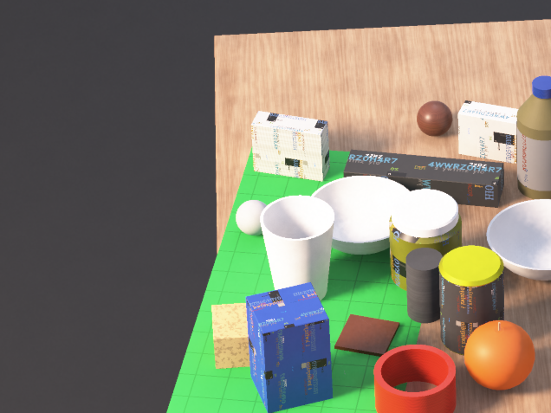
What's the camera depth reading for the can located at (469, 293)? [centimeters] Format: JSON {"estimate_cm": 396}
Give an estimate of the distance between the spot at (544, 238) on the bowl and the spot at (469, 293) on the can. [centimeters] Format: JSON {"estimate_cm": 25}
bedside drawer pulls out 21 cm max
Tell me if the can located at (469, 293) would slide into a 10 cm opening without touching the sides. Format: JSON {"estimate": true}
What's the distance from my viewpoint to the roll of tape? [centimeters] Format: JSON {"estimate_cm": 397}
